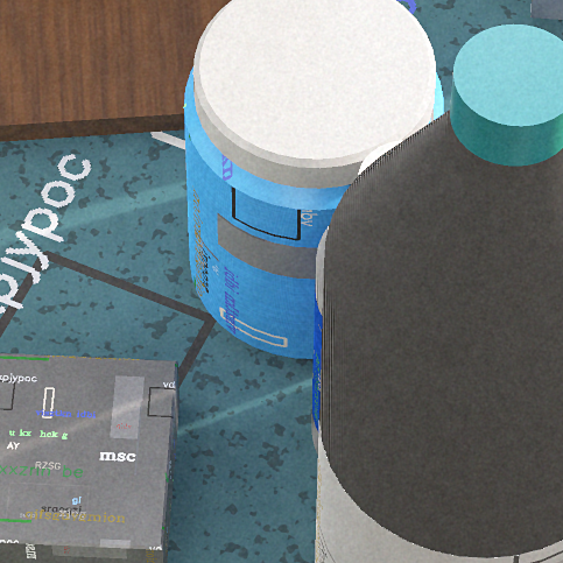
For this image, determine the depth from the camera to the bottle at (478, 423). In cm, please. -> 75.3
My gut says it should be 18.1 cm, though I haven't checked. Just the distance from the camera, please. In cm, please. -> 75.3
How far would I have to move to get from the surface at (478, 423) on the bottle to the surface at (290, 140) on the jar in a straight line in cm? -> 20.6
